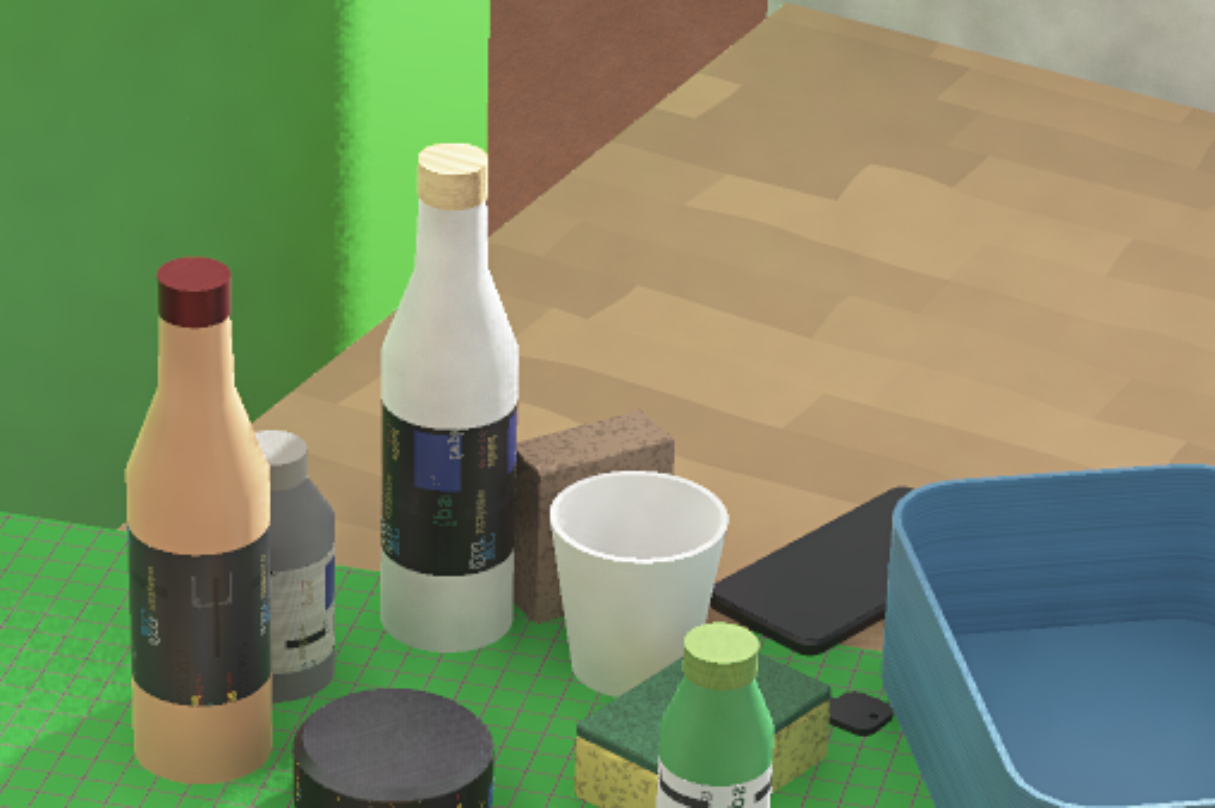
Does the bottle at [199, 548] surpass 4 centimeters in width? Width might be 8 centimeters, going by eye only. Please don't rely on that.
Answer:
yes
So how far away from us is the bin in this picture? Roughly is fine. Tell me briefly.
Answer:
Along the camera's viewing axis, the bin is 214 centimeters out.
